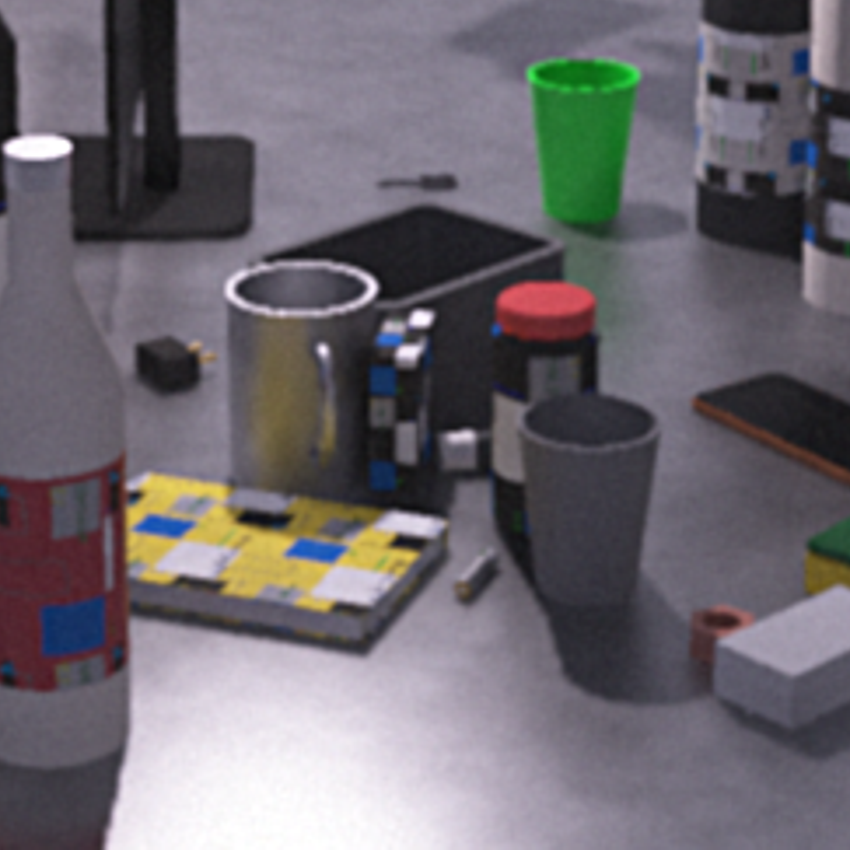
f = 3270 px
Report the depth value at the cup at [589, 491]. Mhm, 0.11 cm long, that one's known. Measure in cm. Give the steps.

0.11 cm can't be right, so I'll go by the picture.
True size ≈ 11.5 cm
Edges: (589, 393), (589, 603)
Size in the image = 603 - 393 = 210 px
Distance from the camera = focal length · true size / size in the image = 3270 · 11.5 / 210 = 179.1 cm
